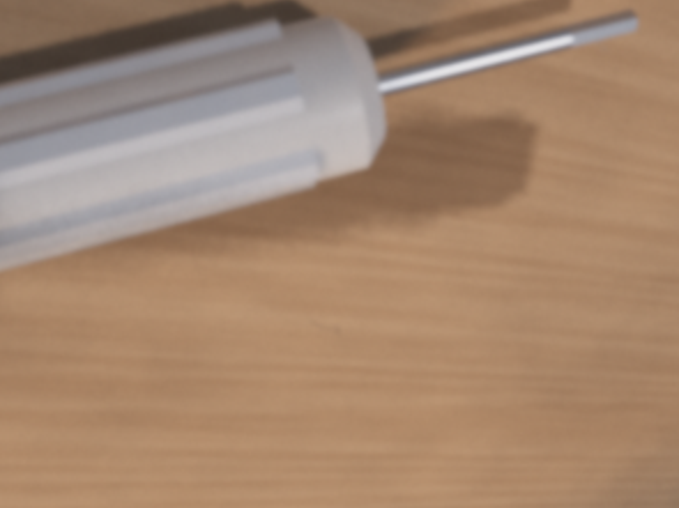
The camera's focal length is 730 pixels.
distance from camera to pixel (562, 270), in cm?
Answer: 14 centimeters.
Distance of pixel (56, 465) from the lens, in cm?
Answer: 13.9 centimeters.
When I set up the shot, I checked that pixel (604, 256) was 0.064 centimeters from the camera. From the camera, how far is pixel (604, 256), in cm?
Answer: 0.064 centimeters can't be right. It looks like about 14.1 centimeters.
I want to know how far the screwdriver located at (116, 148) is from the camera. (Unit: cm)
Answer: 8.3 centimeters.
